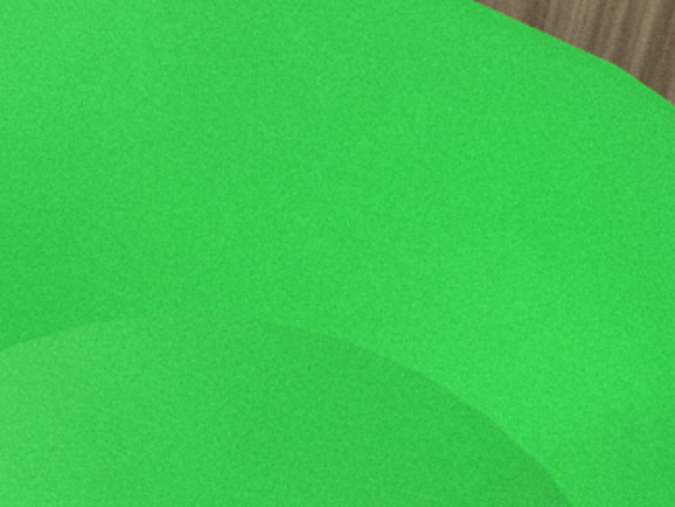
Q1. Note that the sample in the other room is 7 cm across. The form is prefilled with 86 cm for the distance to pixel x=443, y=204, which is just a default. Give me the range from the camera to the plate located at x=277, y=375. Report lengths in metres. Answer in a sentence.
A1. Measured from the camera, the plate located at x=277, y=375 is 0.192 metres away.

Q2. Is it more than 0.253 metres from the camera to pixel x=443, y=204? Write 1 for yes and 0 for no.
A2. 0

